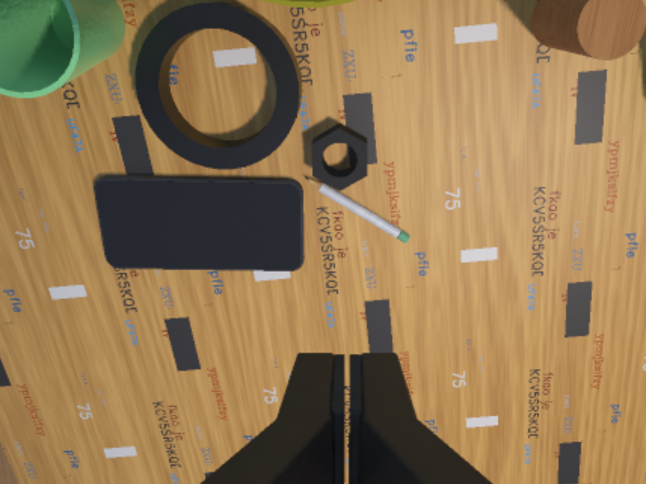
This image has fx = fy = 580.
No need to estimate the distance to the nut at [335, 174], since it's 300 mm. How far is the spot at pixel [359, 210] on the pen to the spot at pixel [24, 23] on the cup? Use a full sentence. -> The distance from the spot at pixel [359, 210] on the pen to the spot at pixel [24, 23] on the cup is 176 mm.
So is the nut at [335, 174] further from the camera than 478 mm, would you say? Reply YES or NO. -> NO.
